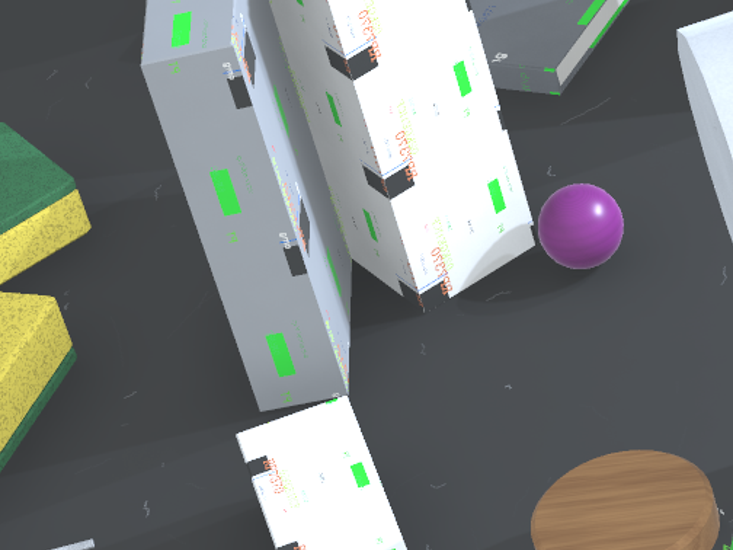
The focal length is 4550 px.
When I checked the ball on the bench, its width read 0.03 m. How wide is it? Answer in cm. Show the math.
Actual span ~ 3.0 cm, as given
Answer: 3.0 cm
